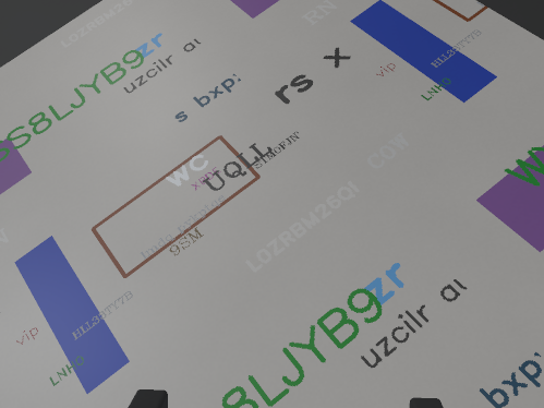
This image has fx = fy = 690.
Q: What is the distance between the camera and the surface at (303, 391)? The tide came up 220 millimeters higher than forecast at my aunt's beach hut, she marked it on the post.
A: 140 millimeters
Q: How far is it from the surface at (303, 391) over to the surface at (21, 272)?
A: 82 millimeters
